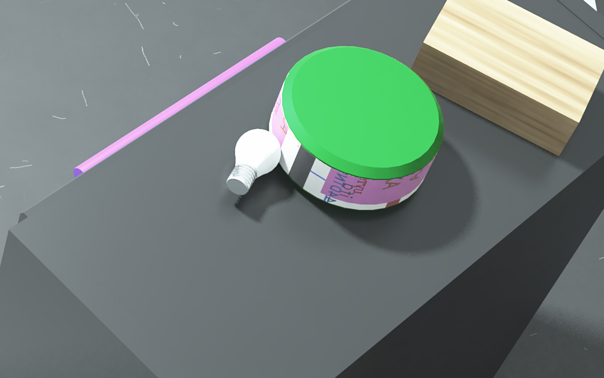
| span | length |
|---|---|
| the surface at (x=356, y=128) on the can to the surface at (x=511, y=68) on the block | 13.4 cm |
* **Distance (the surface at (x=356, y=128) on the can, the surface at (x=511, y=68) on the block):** 13.4 cm
